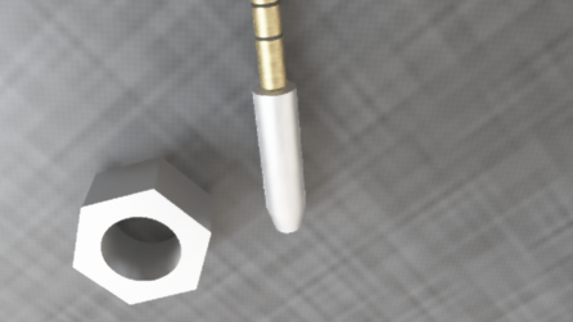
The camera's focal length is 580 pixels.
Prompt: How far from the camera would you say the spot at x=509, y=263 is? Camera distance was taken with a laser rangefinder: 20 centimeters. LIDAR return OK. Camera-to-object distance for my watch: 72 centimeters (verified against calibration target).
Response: 20 centimeters.

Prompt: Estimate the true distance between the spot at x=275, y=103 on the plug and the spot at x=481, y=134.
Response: 6 centimeters.

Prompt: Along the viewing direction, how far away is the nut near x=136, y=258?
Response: 18 centimeters.

